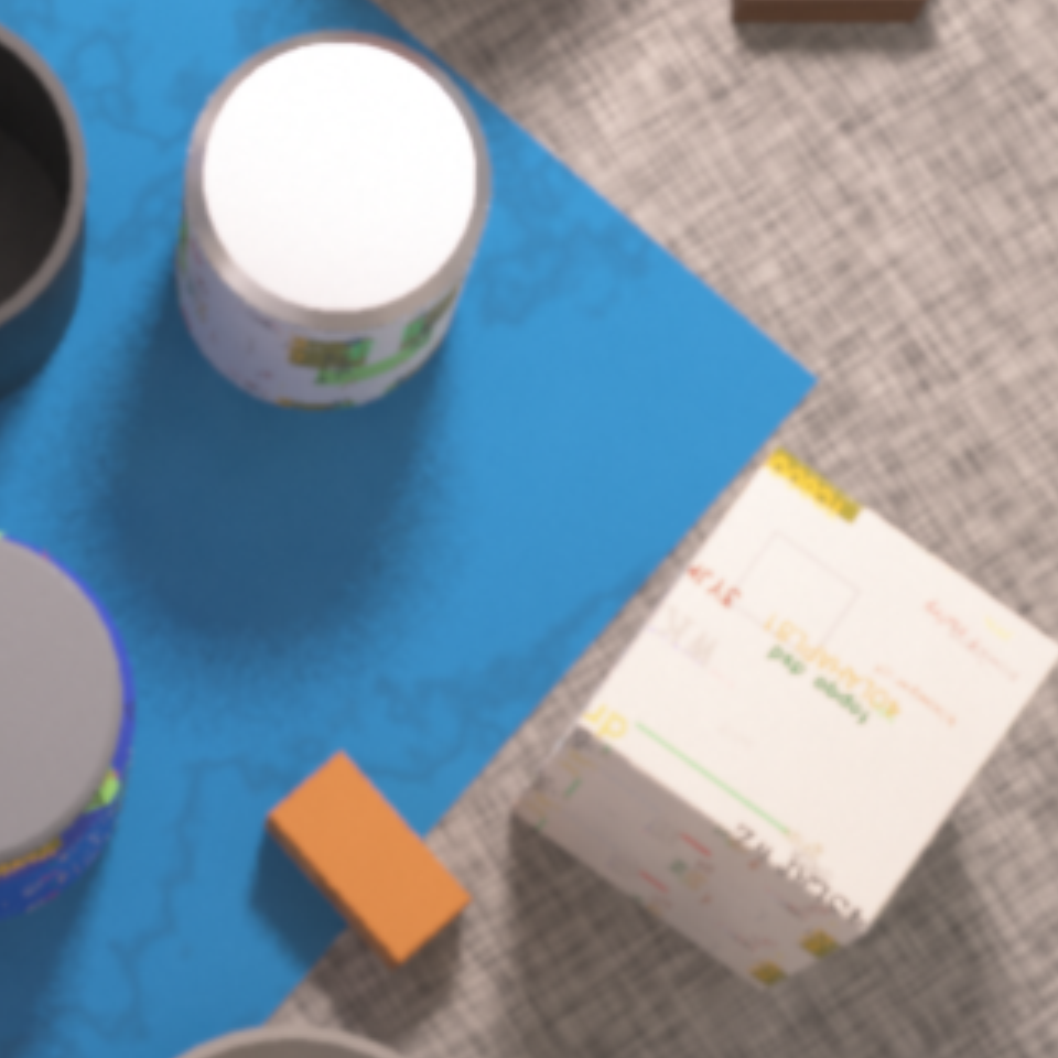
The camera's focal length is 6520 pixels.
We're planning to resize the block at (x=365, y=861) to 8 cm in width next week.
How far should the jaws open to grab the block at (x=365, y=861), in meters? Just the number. 0.02
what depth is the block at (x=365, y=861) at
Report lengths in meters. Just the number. 1.48
